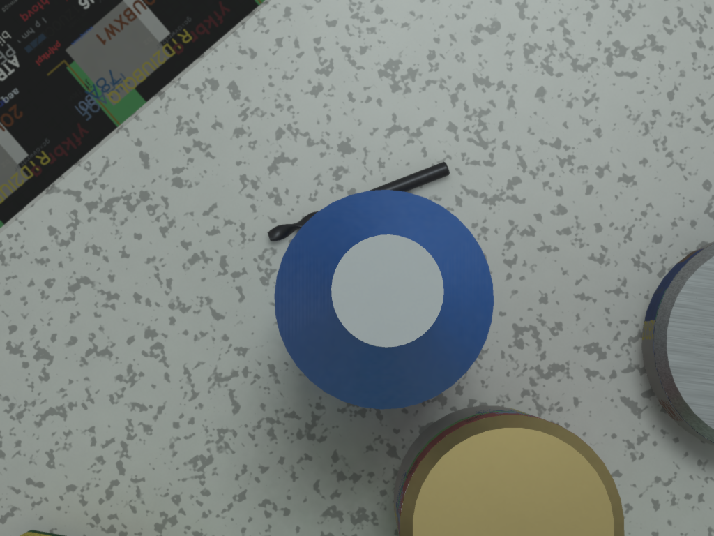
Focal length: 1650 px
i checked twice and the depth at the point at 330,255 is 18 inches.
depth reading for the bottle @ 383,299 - 16.6 inches
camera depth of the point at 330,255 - 18 inches
